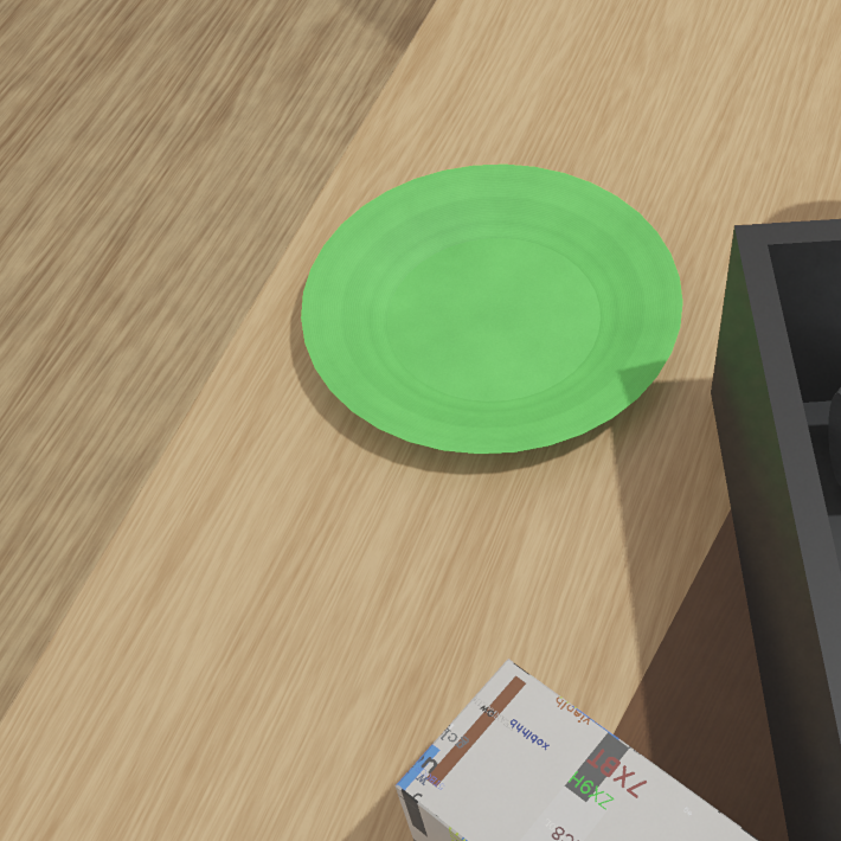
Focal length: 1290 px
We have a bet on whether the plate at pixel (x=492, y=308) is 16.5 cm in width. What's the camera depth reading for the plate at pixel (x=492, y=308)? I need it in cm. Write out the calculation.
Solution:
Real span ~ 19.7 cm
Opposite edges: (302, 309), (681, 309)
Apparent span = 681 - 302 = 379 px
Depth = focal length * real span / apparent span = 1290 * 19.7 / 379 = 67.1 cm
